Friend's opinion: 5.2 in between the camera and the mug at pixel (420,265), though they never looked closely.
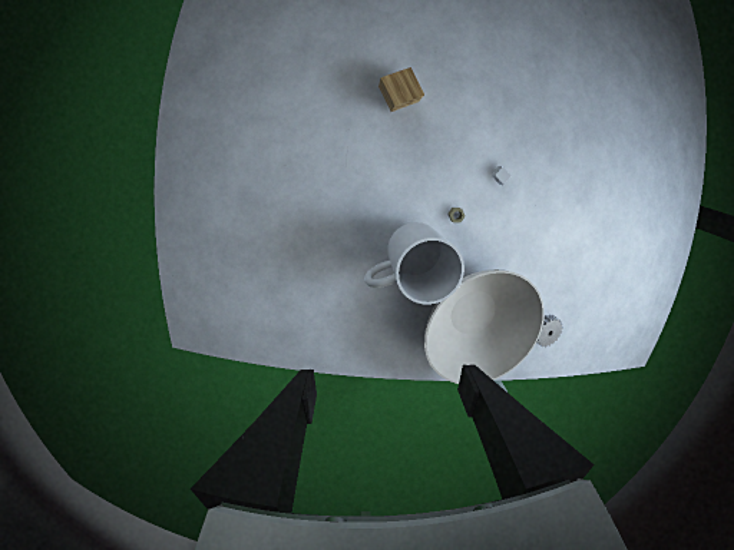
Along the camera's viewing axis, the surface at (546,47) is 11.3 in out.
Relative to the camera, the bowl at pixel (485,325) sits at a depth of 17.2 in.
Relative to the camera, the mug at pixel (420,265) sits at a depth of 15.7 in.
